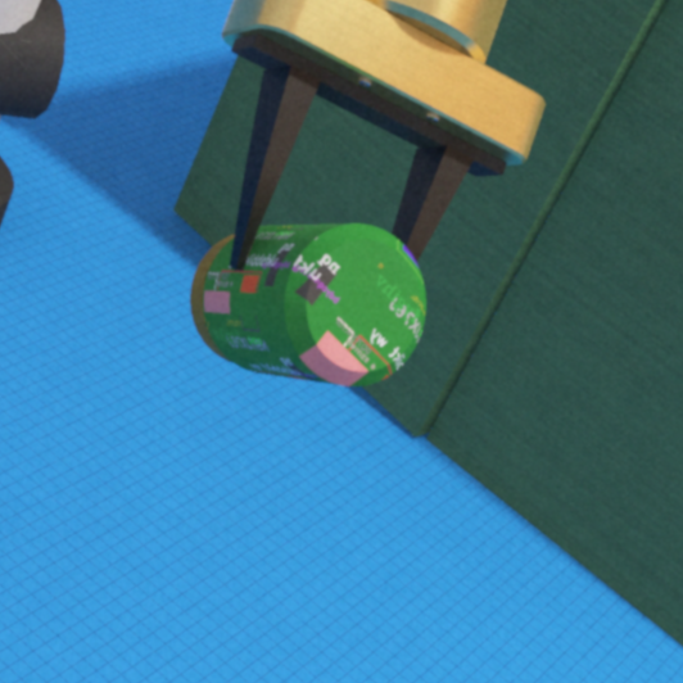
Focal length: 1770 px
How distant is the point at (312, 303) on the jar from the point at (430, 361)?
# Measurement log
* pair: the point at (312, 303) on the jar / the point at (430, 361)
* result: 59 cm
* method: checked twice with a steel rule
59 cm
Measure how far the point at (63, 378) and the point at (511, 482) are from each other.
38.5 cm
